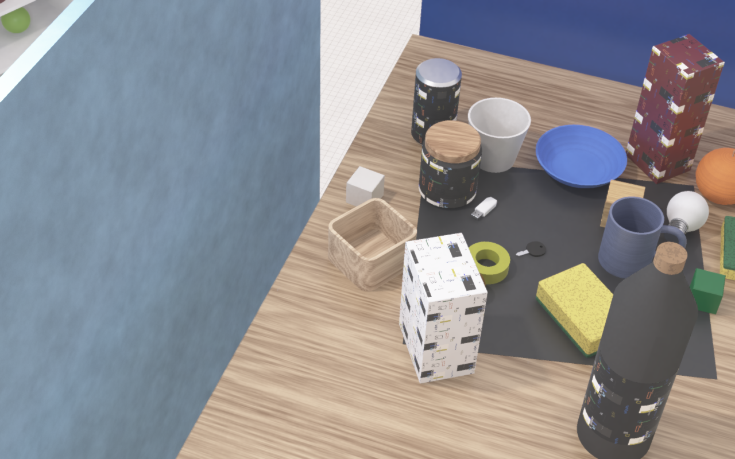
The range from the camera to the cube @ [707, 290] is 4.8 ft.
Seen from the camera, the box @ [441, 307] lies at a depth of 4.3 ft.
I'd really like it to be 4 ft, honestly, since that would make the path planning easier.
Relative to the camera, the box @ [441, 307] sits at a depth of 4.3 ft.
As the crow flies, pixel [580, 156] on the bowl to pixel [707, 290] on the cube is 1 ft.
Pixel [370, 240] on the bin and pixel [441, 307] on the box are 0.9 ft apart.
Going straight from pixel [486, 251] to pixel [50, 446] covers 2 ft.
